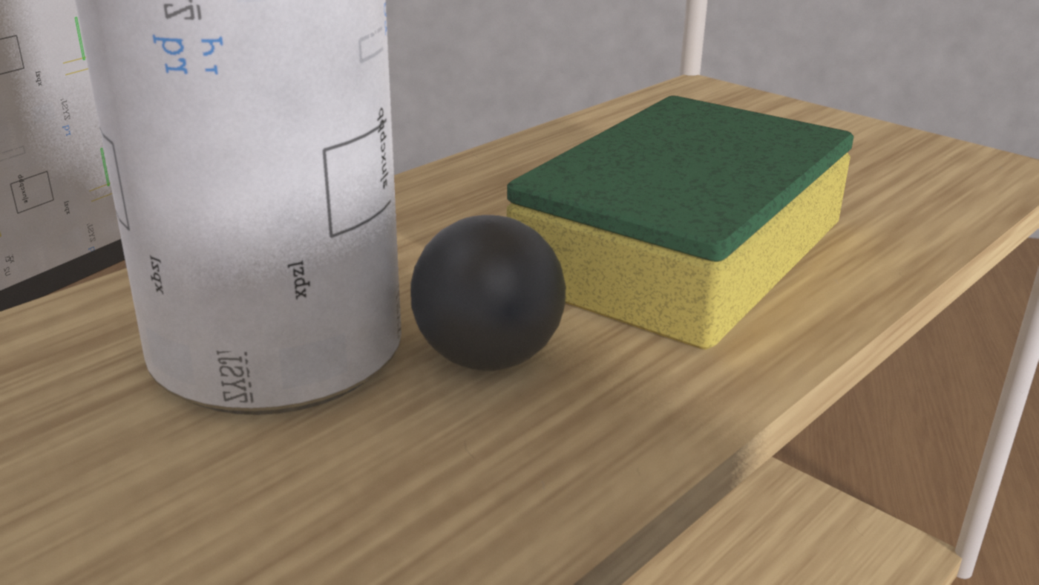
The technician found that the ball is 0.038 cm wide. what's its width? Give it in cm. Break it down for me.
0.038 cm can't be right, so I'll go by the picture.
Distance from the camera ~ 24.8 cm
Edge pixels: (410, 292), (565, 292)
Size in pixels = 565 - 410 = 155 px
Focal length ~ 1000 px
Real size = distance from the camera * size in pixels / focal length = 24.8 * 155 / 1000 = 3.8 cm
